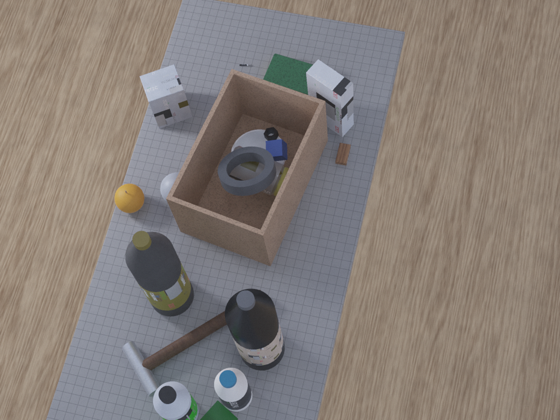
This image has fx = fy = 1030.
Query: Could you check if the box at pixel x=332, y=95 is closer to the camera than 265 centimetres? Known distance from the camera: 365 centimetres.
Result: no
